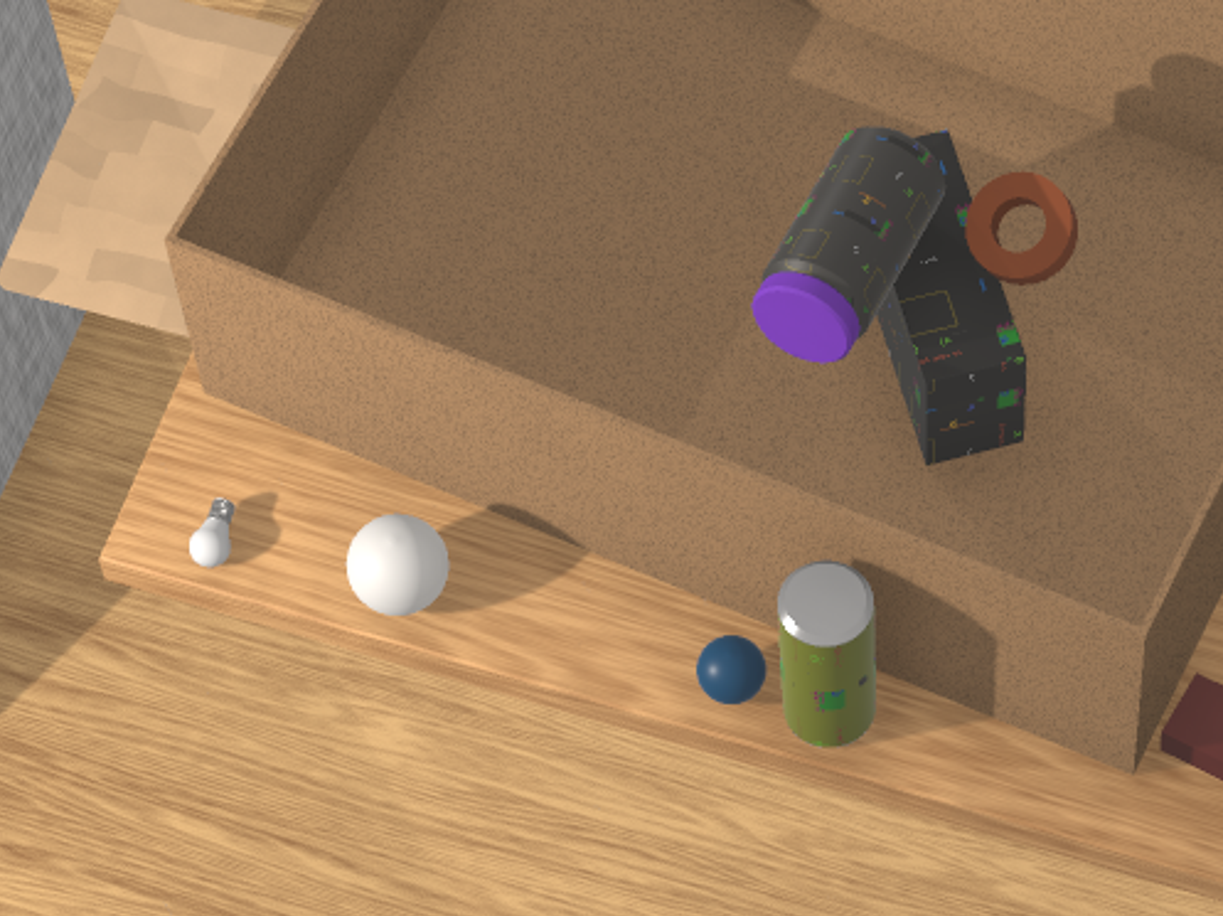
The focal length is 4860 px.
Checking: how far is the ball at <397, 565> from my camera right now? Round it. 276 centimetres
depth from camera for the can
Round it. 265 centimetres
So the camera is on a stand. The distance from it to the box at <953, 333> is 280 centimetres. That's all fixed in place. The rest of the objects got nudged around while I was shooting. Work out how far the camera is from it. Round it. 280 centimetres
